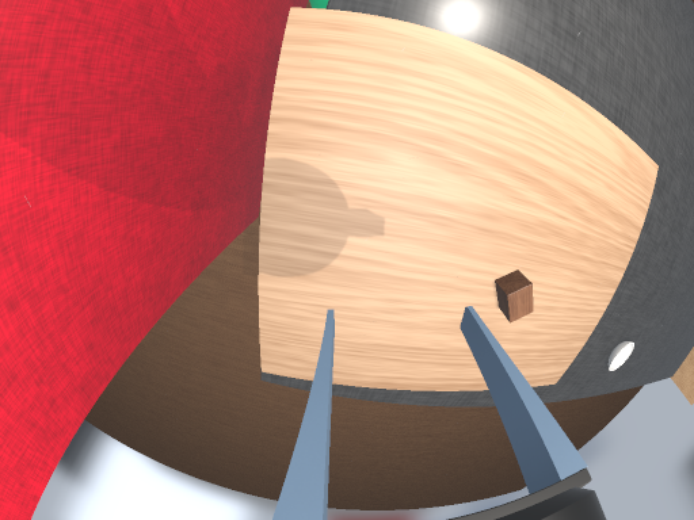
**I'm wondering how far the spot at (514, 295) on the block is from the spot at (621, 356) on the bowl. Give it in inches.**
19.4 inches

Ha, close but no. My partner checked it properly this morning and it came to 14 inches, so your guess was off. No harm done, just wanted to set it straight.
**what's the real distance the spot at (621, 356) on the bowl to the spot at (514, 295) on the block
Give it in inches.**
14 inches

